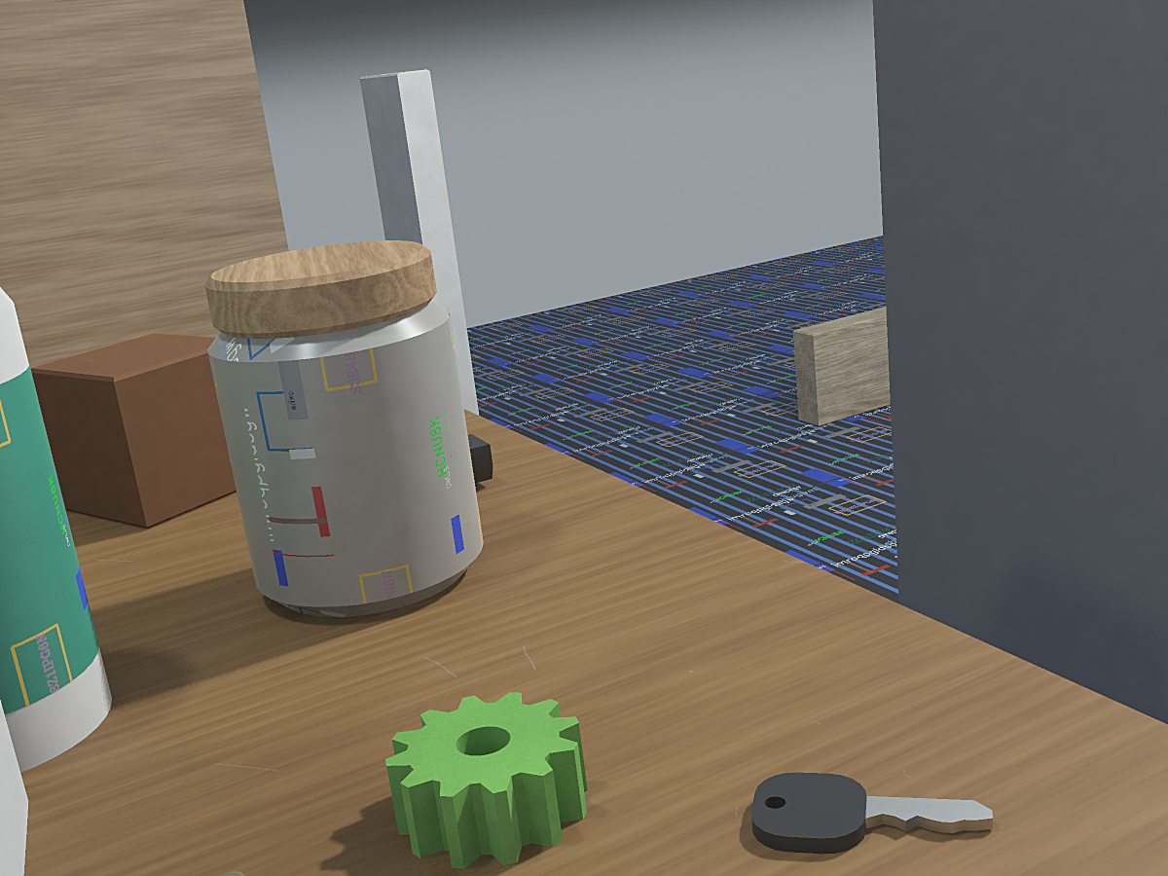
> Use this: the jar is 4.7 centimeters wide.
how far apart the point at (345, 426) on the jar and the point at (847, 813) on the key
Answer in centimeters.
12
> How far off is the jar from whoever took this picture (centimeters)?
24.3
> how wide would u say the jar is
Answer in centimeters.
4.7
